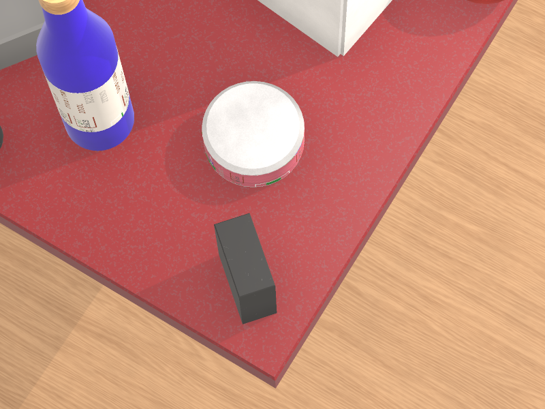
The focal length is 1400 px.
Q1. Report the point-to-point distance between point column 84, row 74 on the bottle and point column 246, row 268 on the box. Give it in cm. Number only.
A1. 19.1

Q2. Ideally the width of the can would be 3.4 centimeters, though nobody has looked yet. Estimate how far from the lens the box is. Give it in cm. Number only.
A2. 107.2

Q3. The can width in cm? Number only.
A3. 8.4

